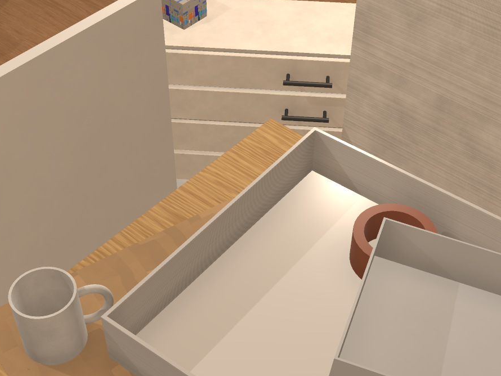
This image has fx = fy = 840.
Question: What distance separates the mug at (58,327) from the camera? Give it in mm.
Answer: around 905 mm

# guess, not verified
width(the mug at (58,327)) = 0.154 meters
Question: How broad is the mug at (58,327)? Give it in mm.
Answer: around 103 mm

